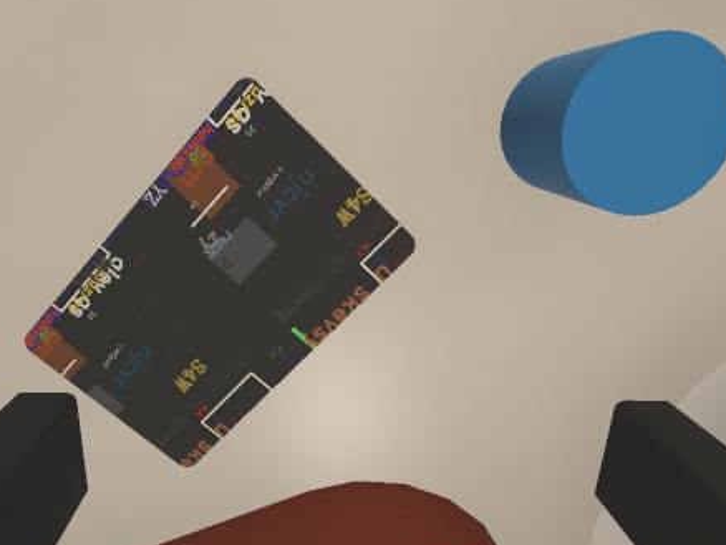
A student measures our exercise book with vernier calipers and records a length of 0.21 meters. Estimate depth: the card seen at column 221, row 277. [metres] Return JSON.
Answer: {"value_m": 0.132}
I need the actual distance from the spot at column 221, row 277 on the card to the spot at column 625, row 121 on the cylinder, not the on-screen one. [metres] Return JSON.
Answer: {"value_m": 0.087}
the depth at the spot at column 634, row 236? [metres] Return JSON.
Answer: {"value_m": 0.137}
